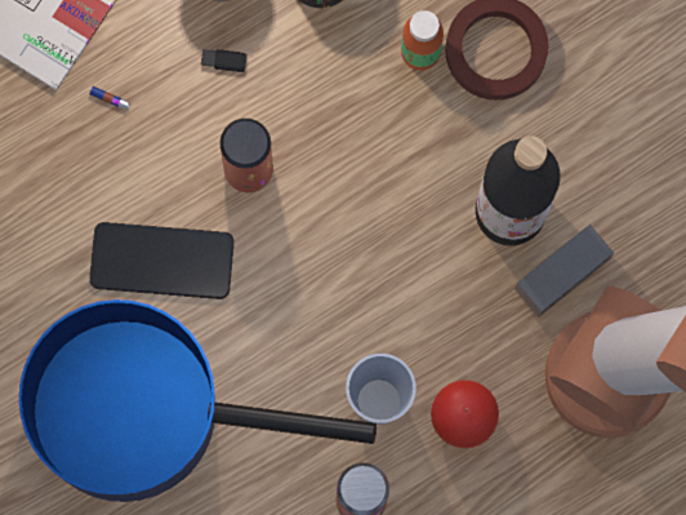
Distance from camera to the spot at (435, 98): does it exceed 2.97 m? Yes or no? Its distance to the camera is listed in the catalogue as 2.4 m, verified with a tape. No.
